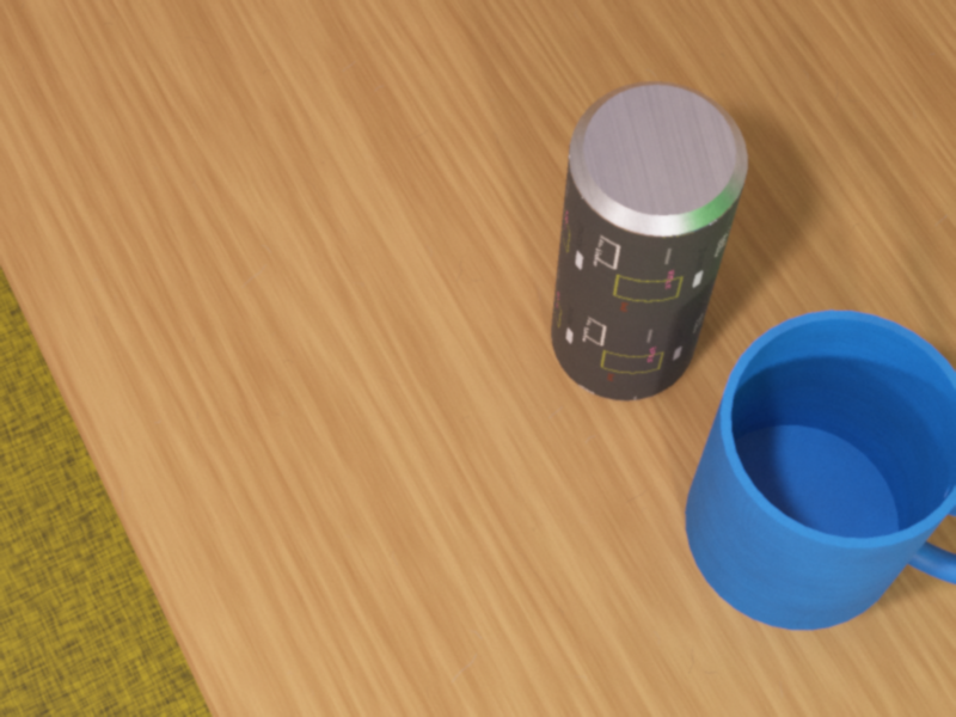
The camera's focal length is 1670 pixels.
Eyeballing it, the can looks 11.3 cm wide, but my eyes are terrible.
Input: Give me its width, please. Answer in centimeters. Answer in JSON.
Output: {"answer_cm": 5.1}
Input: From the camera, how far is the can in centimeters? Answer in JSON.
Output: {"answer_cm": 48.8}
